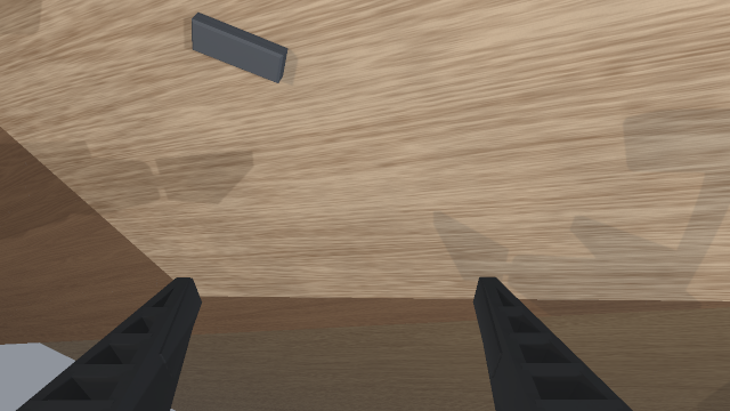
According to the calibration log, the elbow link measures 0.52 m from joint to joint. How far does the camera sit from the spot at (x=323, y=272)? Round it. 0.42 m
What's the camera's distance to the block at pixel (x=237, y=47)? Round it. 0.24 m
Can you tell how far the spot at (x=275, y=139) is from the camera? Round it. 0.3 m
